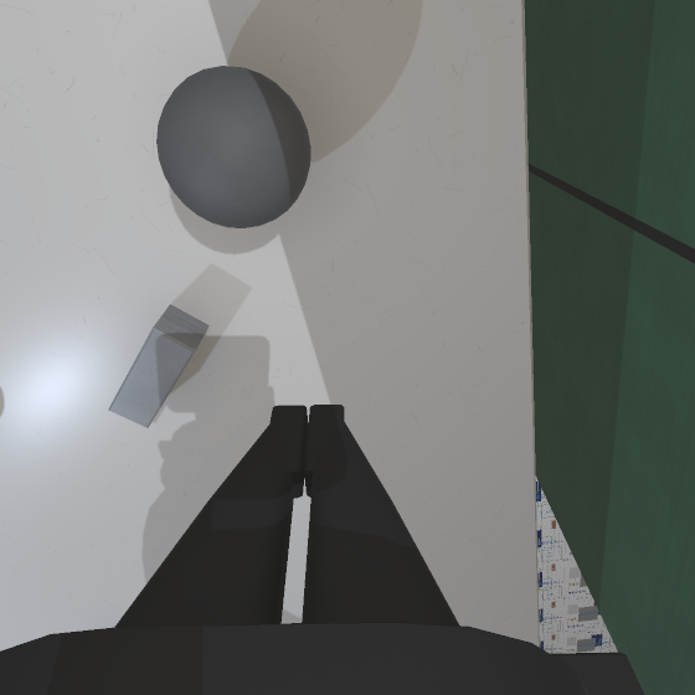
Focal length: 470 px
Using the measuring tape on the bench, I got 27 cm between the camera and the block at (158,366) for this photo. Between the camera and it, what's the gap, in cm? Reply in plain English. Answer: 27 cm, going by the figure you gave.
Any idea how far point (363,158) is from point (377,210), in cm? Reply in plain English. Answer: Straight line: 2.8 cm.
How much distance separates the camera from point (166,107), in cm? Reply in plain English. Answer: The depth is 18.8 cm.
